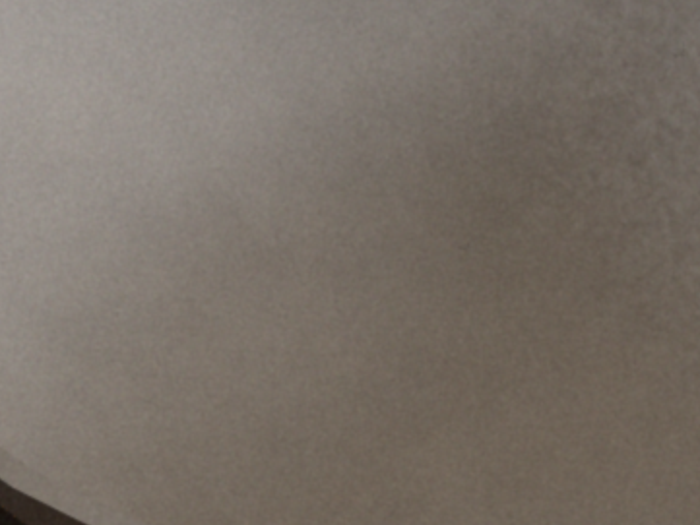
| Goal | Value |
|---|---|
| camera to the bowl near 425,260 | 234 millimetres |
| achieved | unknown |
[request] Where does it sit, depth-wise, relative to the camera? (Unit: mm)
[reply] around 268 millimetres
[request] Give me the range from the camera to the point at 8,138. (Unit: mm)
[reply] around 255 millimetres
